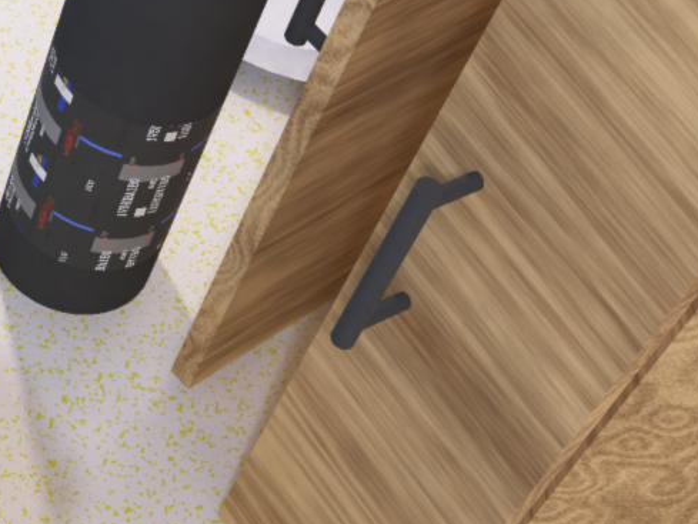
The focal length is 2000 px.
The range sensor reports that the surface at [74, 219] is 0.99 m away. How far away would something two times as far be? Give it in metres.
1.98 m.
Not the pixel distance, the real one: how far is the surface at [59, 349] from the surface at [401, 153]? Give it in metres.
0.205 m.
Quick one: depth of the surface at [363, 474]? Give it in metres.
0.89 m.
